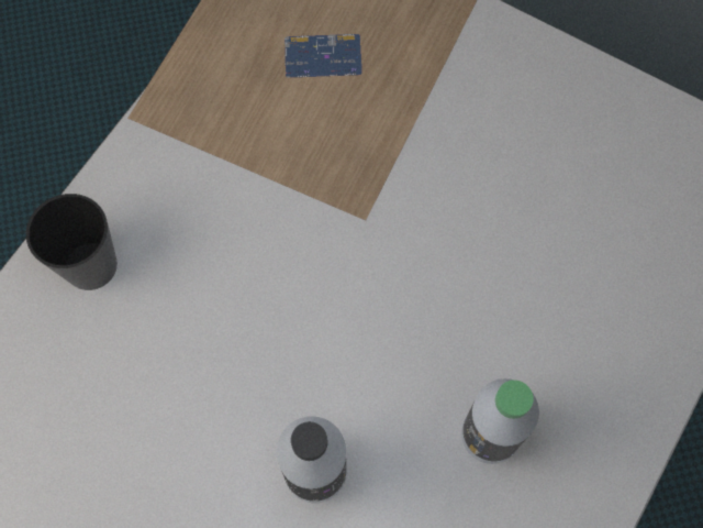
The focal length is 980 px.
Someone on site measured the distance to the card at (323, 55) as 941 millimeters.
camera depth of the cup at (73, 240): 855 millimeters
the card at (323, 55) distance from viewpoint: 941 millimeters
